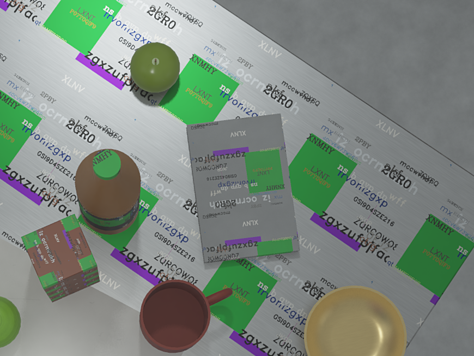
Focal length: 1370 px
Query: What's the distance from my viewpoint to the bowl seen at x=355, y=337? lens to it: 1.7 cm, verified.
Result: That 1.7 cm doesn't fit this picture. I'd estimate 1.73 metres.
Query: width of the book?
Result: 0.12 metres
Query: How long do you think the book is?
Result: 0.18 metres
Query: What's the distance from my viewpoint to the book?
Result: 1.74 metres
